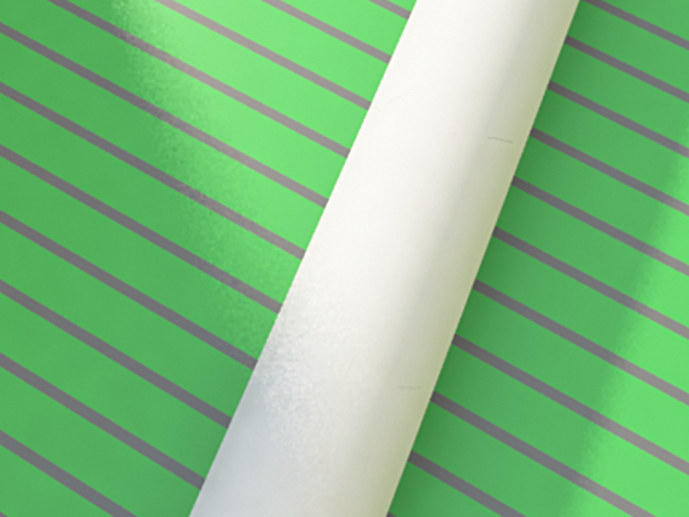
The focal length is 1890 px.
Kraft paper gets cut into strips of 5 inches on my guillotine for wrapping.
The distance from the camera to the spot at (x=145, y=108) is 12 inches.
